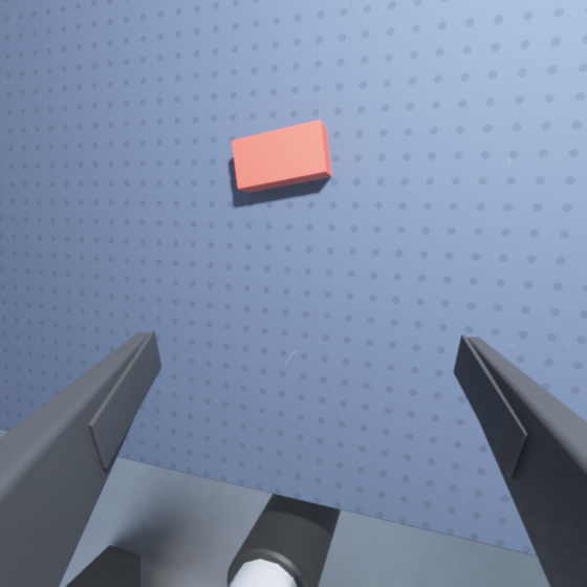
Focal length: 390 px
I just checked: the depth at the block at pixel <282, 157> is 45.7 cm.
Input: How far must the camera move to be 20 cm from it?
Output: 25.7 cm
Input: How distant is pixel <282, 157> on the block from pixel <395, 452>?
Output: 37.8 cm
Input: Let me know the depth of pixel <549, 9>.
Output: 39.5 cm
